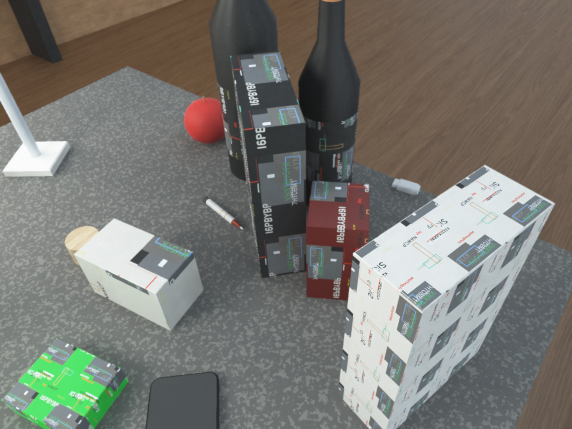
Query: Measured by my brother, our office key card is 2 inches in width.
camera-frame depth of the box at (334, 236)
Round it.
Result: About 19 inches.
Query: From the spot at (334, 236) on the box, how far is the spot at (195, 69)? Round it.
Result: About 94 inches.
